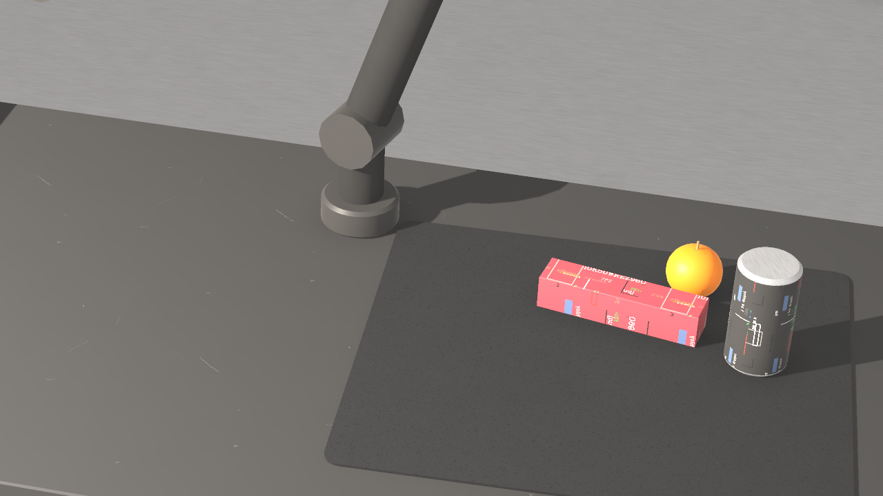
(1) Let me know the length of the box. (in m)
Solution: 0.18 meters, roughly.
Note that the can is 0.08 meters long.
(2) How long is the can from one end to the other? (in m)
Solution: That's given as 0.08 meters.
